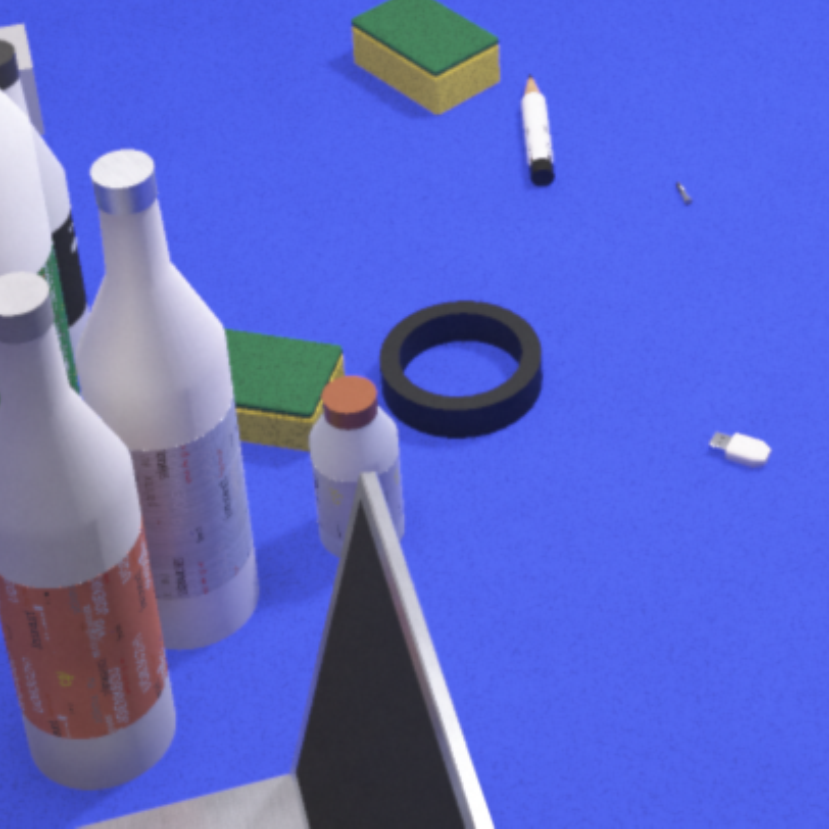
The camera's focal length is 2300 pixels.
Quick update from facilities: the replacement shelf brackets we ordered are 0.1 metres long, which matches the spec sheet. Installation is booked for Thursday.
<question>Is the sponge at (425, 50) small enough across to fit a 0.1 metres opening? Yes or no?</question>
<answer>yes</answer>
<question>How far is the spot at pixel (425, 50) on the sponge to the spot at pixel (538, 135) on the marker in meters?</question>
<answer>Measured point to point, the spot at pixel (425, 50) on the sponge and the spot at pixel (538, 135) on the marker are 0.11 metres apart.</answer>
